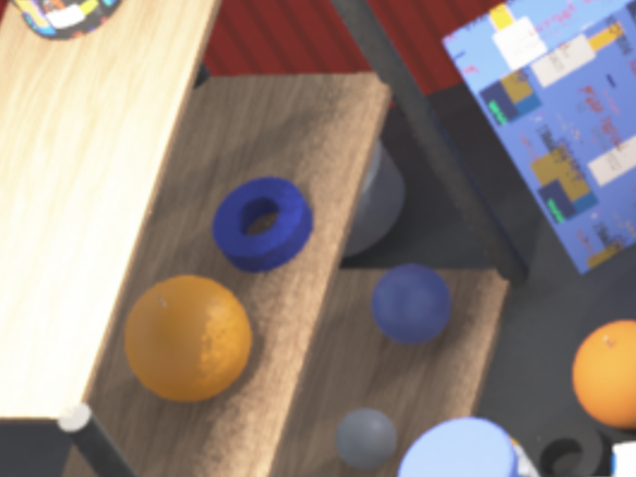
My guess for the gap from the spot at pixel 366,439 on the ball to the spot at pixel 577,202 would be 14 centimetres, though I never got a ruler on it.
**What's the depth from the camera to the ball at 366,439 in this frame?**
382 centimetres

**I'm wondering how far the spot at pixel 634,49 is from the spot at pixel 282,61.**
50 centimetres

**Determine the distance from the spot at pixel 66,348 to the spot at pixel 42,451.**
61 centimetres

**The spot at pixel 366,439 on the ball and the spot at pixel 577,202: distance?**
22 centimetres

